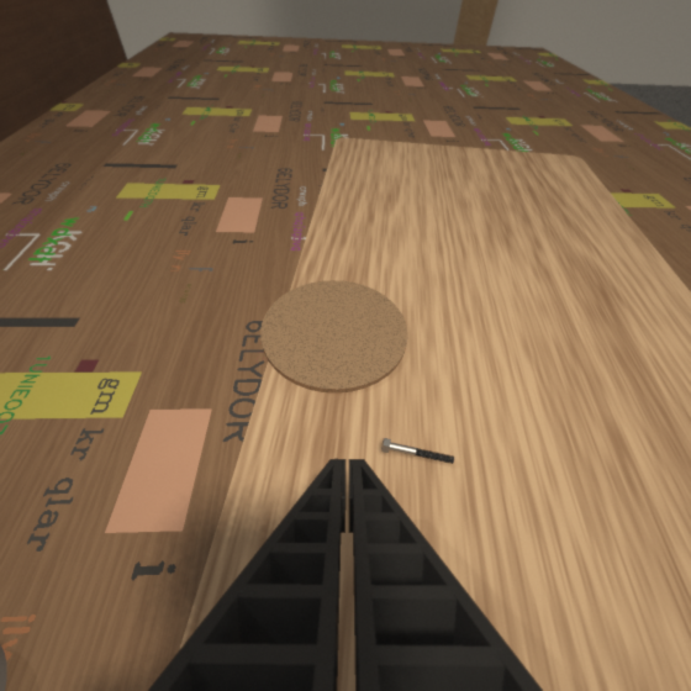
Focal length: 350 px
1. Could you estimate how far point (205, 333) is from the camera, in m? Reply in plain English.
Point (205, 333) sits 0.21 m from the camera.
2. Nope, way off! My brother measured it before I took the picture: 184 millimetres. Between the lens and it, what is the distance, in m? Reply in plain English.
Measured from the camera, point (205, 333) is 0.184 m away.
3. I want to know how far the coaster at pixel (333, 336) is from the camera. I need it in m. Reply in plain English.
Measured from the camera, the coaster at pixel (333, 336) is 0.181 m away.
